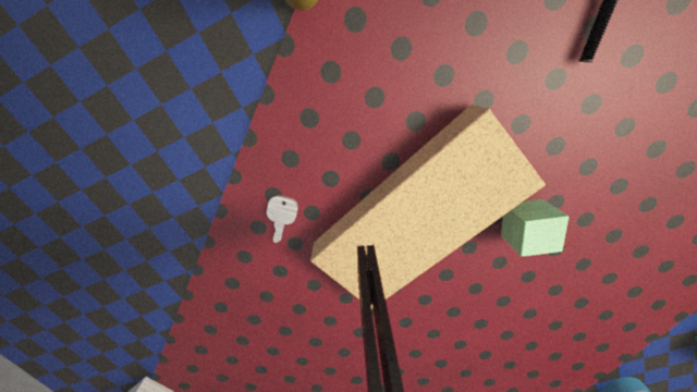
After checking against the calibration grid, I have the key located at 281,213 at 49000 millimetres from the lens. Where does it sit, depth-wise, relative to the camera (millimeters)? It looks closer to 224 millimetres, so I'd double-check that 49000 millimetres.
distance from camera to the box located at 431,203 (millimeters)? Approx. 194 millimetres.
